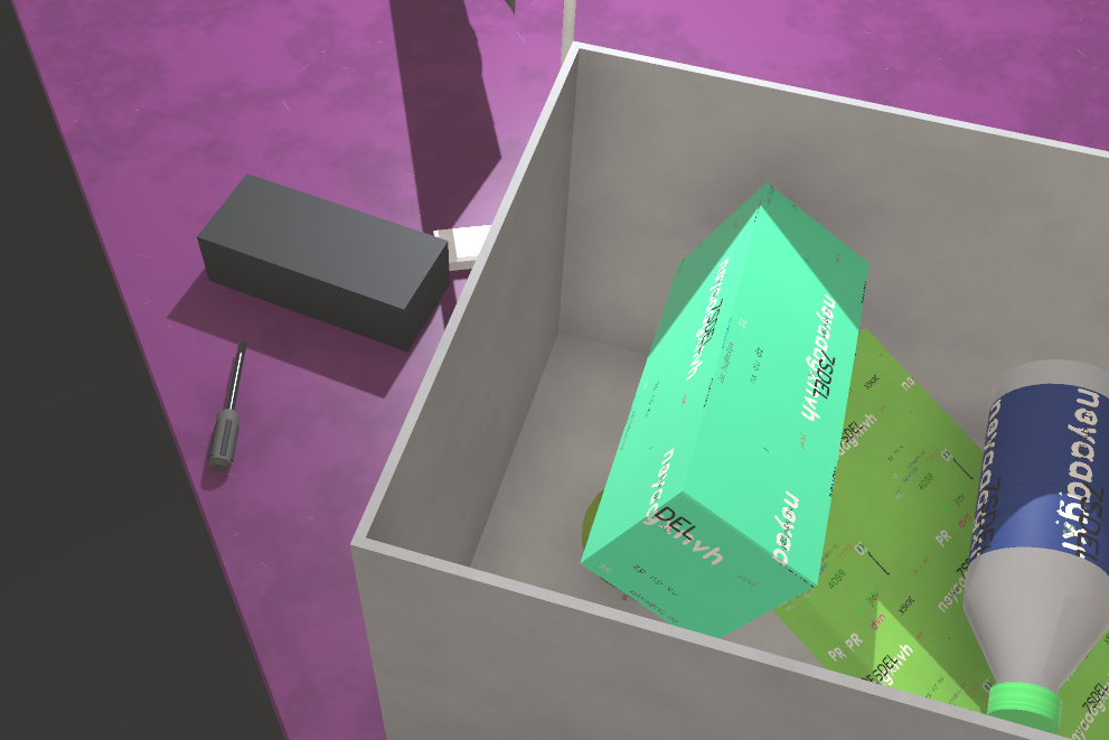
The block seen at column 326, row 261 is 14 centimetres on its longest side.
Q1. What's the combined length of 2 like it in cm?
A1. 28 centimetres

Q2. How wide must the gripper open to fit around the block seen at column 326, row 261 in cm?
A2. 6.6 centimetres

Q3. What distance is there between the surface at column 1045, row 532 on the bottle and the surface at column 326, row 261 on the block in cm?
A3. 39.8 centimetres

